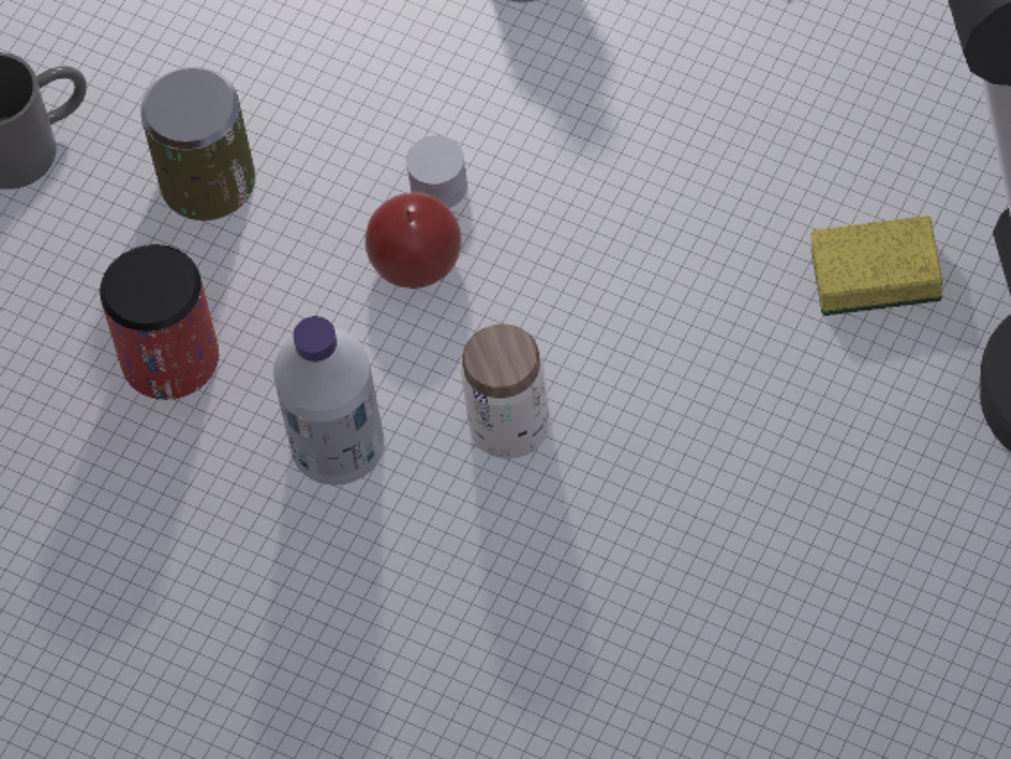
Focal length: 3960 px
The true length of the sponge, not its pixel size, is 0.3 feet.
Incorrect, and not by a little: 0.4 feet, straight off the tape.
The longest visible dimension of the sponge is 0.4 feet.
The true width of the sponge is 0.3 feet.
